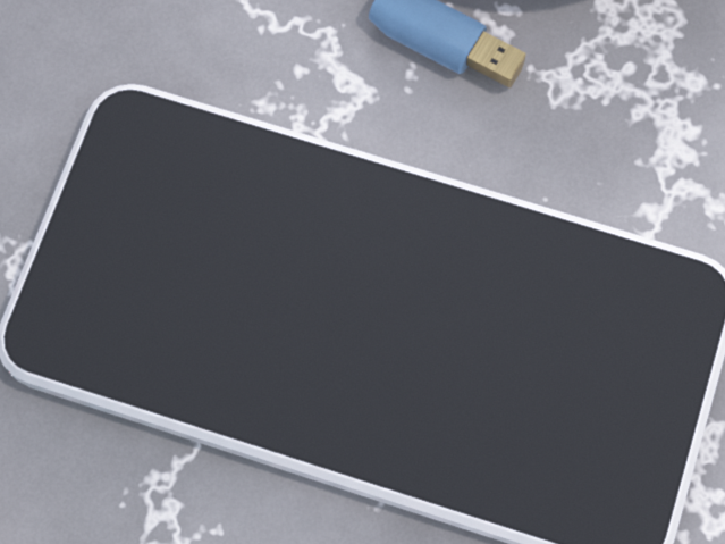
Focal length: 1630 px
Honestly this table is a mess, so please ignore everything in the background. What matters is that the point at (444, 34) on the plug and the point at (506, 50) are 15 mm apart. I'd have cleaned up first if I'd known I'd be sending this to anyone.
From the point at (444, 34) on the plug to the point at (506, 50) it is 15 mm.
